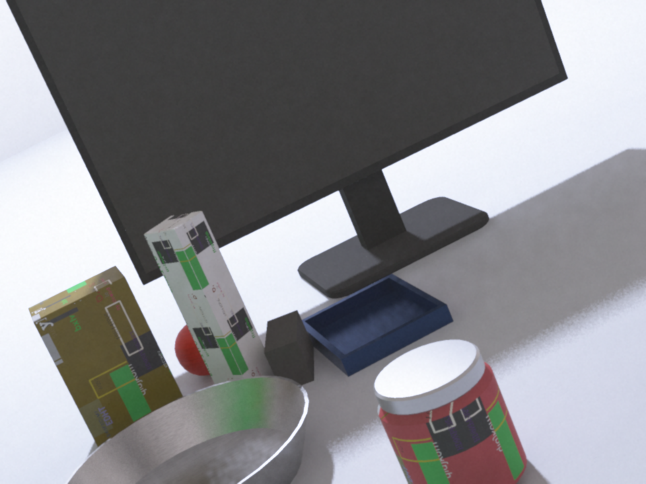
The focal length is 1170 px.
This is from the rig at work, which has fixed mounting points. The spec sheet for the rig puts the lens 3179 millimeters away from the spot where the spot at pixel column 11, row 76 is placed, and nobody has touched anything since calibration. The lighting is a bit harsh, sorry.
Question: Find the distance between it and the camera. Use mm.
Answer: It's 3179 millimeters.

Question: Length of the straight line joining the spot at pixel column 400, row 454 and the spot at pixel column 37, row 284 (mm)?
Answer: Straight line: 1090 millimeters.

